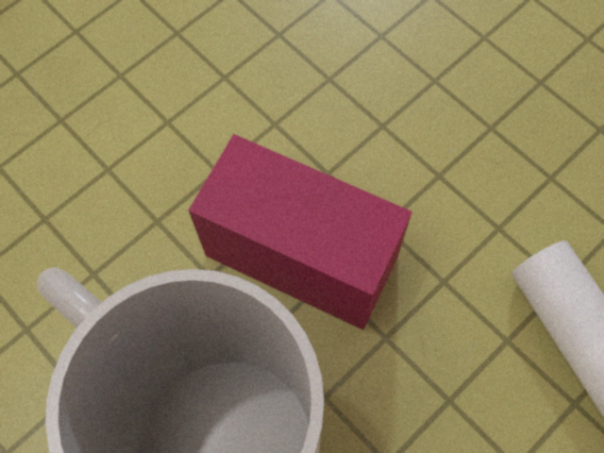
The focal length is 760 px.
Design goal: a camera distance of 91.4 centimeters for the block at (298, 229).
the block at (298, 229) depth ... 26.8 centimeters
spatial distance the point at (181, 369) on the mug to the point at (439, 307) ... 10.5 centimeters
